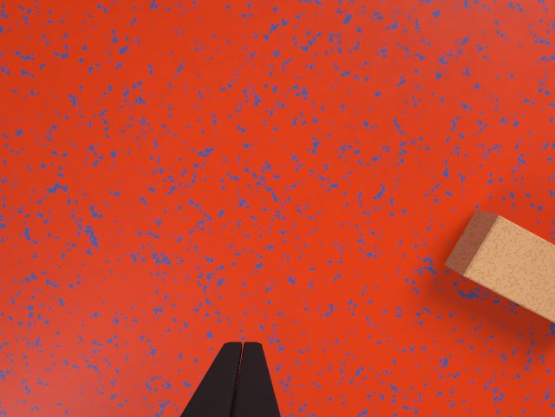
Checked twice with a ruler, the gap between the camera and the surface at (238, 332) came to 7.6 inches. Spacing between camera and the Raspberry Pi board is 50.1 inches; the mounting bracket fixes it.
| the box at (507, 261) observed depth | 6.7 inches |
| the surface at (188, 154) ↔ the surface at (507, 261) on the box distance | 6.5 inches |
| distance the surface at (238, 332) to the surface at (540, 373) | 6.9 inches |
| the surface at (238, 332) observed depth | 7.6 inches |
